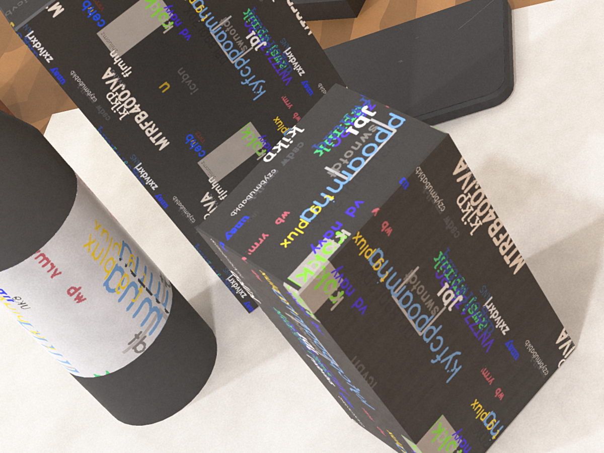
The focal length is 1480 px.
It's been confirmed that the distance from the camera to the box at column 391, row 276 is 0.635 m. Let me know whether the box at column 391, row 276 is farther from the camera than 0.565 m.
Yes.
